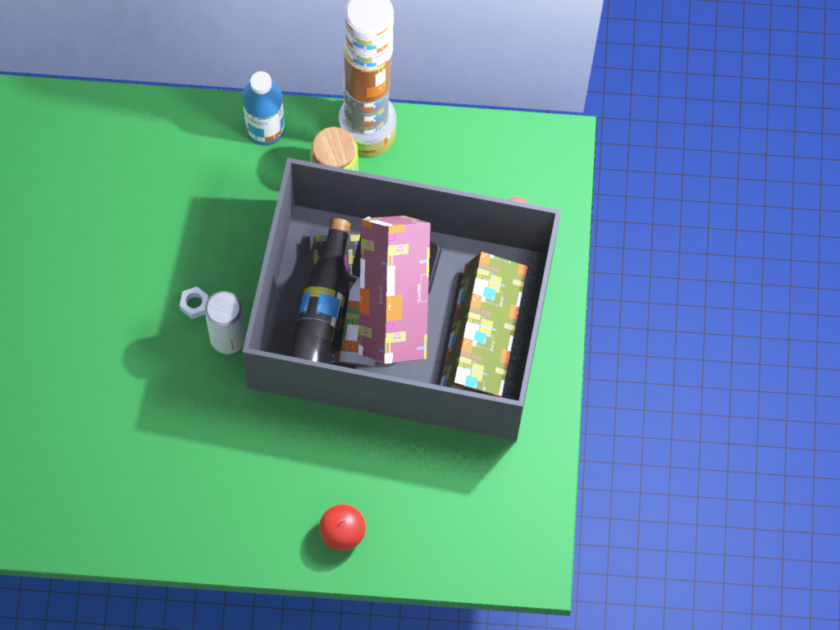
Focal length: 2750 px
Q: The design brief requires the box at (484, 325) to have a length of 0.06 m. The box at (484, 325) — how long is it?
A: 0.21 m
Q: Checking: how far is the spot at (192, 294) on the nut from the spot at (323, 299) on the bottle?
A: 0.21 m
